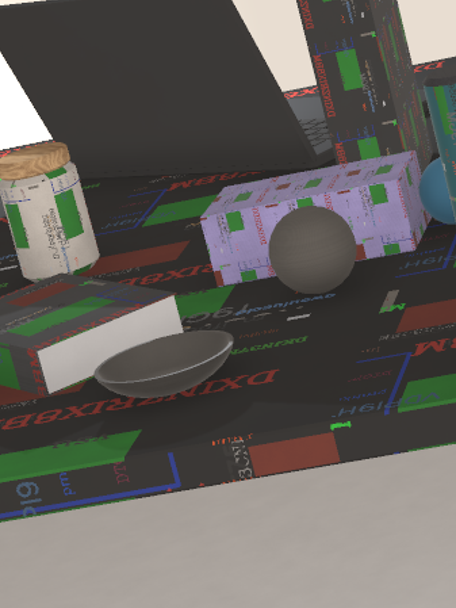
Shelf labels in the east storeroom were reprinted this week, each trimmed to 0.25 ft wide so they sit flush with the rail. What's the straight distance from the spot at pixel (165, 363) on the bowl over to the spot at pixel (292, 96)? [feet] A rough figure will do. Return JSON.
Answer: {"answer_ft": 3}
